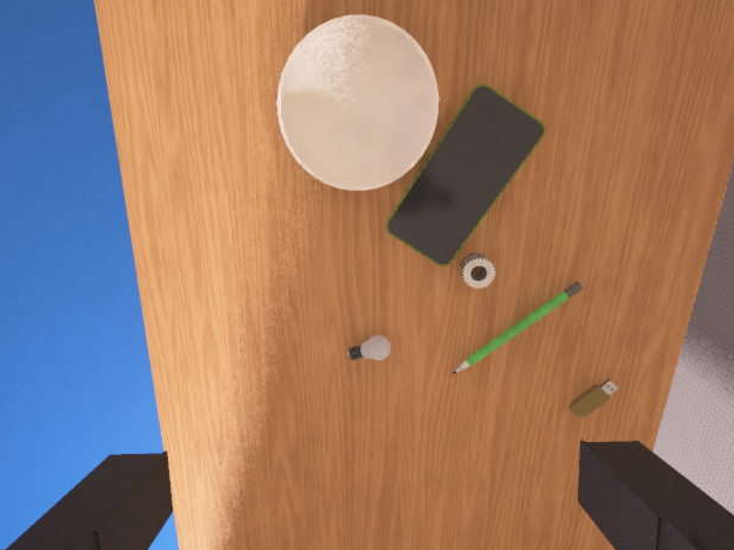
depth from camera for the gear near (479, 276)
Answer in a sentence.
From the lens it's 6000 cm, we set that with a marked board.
That 6000 cm doesn't fit this picture. I'd estimate 36.8 cm.

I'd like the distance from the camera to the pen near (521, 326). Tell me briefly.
38.1 cm, roughly.

